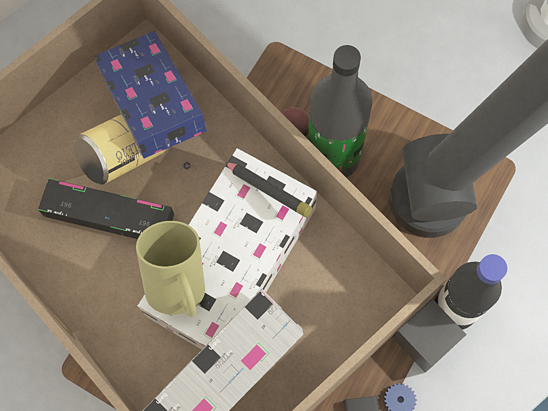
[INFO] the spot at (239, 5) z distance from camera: 52.9 inches
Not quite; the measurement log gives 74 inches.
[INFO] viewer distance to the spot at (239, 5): 74 inches
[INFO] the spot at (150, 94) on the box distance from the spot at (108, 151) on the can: 5.2 inches
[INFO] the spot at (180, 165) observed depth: 69.6 inches
